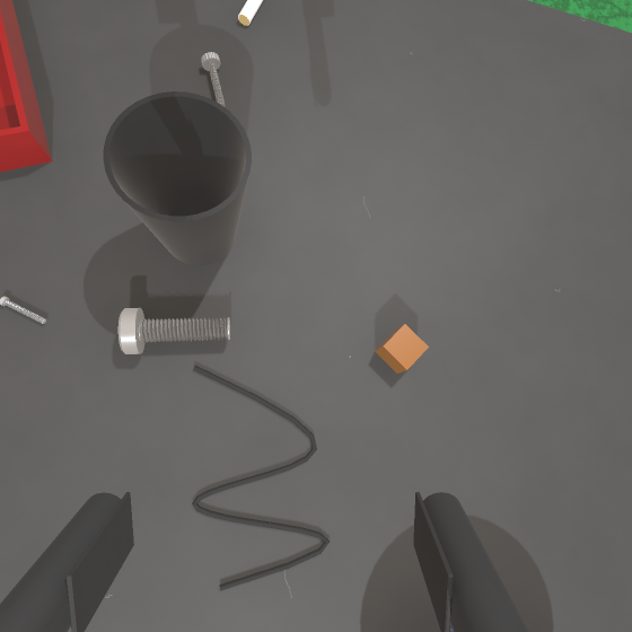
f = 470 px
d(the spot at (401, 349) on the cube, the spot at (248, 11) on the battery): 11.7 inches
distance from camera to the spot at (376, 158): 15 inches
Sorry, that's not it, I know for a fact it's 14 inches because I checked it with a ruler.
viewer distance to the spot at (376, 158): 14 inches
